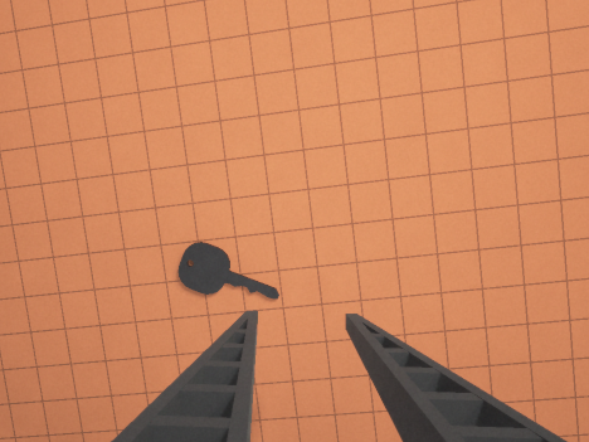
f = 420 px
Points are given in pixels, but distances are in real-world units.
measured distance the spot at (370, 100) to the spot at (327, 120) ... 1 in.
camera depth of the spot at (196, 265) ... 9.2 in.
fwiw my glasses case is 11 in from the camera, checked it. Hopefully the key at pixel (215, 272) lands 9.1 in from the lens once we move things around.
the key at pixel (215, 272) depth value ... 9.3 in.
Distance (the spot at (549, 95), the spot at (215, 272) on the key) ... 7.9 in.
